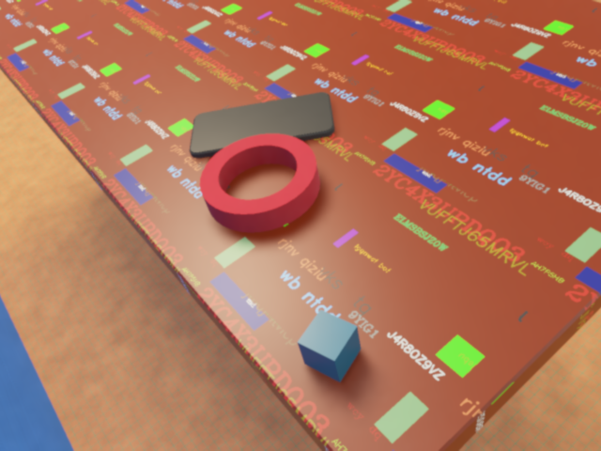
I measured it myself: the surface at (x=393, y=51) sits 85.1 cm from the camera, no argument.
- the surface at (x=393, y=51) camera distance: 85.1 cm.
